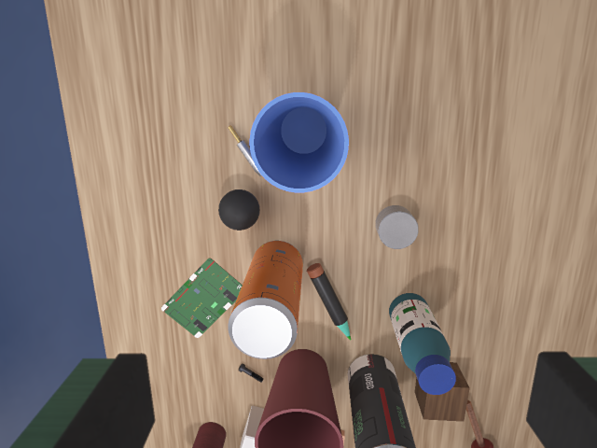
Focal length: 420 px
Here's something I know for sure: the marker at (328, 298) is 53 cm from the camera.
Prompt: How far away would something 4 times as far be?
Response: 212 cm

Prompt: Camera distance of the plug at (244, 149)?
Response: approximately 48.7 cm

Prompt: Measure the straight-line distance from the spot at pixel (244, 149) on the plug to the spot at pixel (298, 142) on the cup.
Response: approximately 6.4 cm

